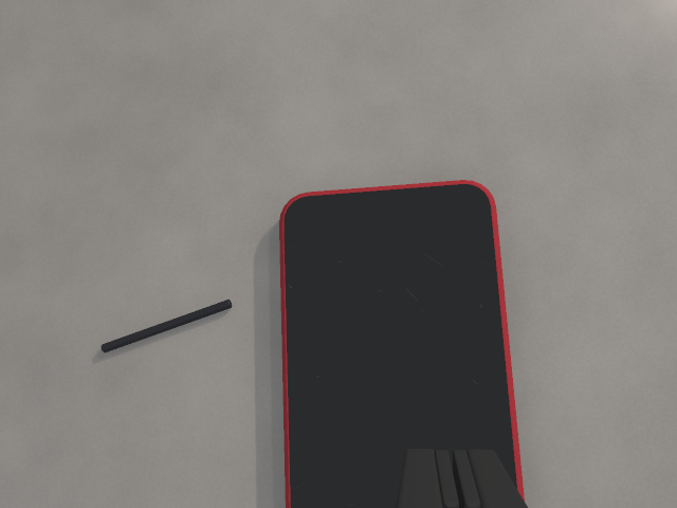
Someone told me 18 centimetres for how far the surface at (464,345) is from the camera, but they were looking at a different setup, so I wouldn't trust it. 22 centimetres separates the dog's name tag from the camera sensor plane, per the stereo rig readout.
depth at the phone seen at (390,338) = 21 centimetres
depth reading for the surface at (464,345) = 21 centimetres
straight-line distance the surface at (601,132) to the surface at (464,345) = 9 centimetres
